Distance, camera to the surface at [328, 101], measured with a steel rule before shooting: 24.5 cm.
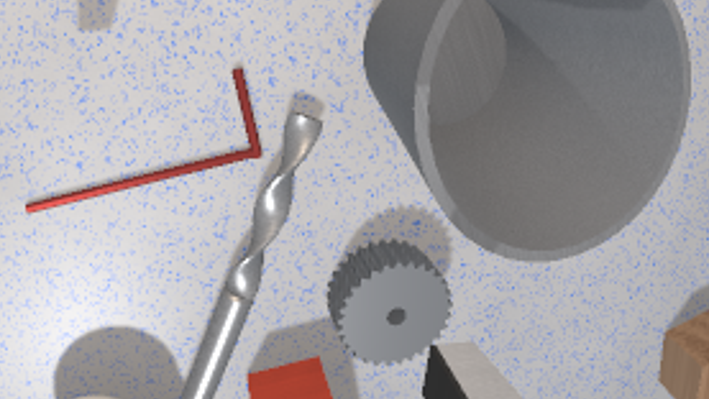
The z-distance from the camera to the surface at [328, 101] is 24.5 cm.
